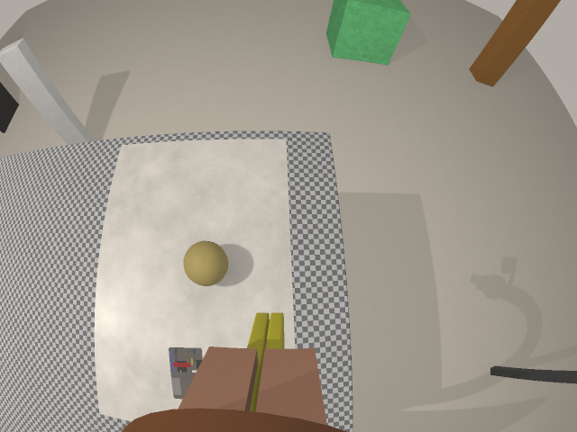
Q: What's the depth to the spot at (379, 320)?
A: 1.238 m
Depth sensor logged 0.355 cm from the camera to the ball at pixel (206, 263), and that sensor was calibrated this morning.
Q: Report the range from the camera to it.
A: That 0.355 cm doesn't fit this picture. I'd estimate 0.355 m.
